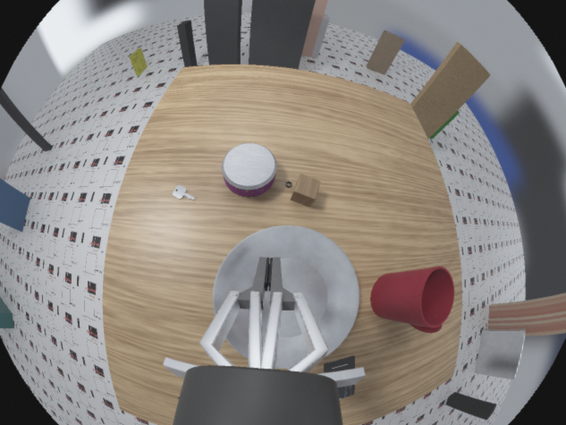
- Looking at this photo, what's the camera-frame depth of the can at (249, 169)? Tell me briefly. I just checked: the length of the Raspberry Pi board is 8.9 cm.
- The can at (249, 169) sits about 27.3 cm away.
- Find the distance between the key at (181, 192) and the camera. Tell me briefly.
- 28 cm, roughly.
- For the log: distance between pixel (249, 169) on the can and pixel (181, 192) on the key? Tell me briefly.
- Close to 11.8 cm.
